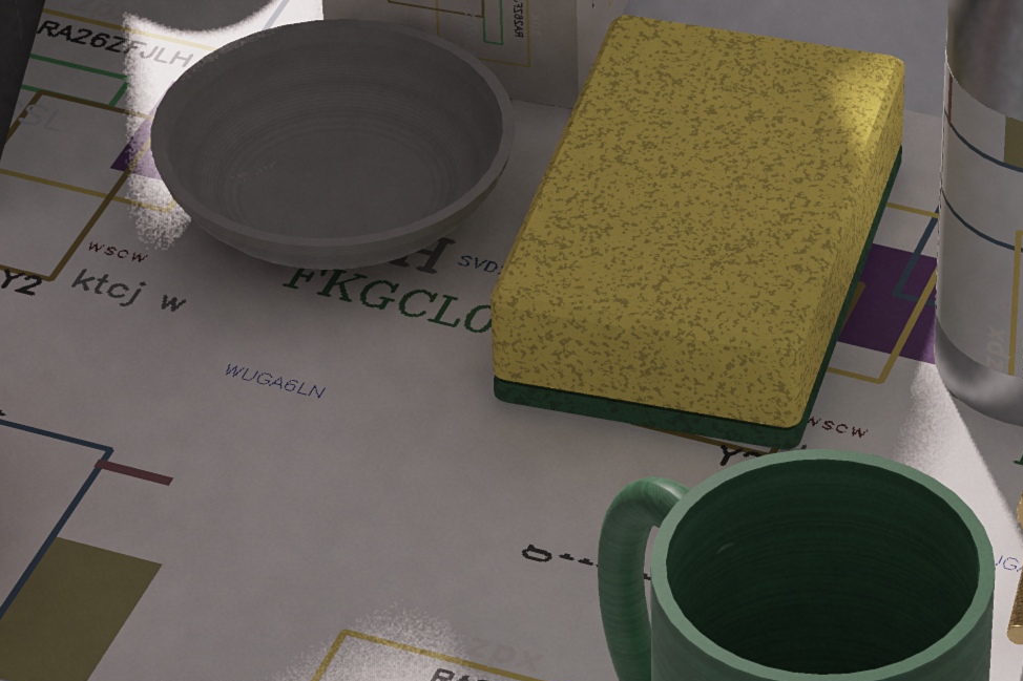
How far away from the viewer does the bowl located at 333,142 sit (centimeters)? 126.8 cm, roughly.
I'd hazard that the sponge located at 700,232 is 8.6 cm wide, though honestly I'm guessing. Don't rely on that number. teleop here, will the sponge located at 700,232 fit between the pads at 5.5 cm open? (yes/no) no
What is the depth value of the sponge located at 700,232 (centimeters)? I'd say 119.6 cm.
